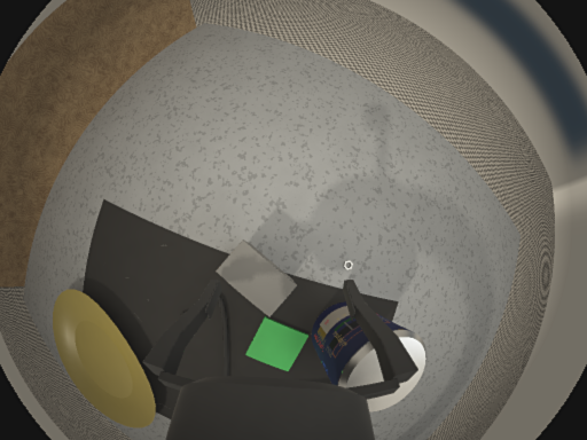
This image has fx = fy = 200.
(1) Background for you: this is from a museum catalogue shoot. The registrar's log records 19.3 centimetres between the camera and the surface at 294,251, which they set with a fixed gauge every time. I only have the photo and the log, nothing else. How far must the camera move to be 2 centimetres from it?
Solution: 17.3 centimetres
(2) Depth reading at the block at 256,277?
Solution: 13.9 centimetres
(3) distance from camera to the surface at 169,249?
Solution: 18 centimetres
